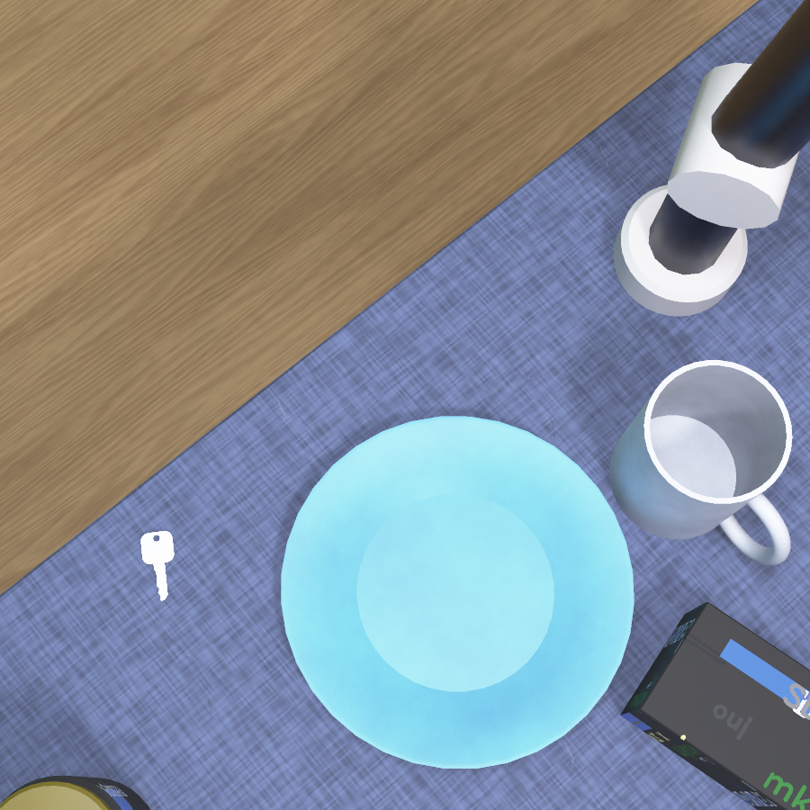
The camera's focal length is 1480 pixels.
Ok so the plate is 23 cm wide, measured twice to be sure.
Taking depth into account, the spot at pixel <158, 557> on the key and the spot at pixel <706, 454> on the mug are 38 cm apart.
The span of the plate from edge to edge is 23 cm.
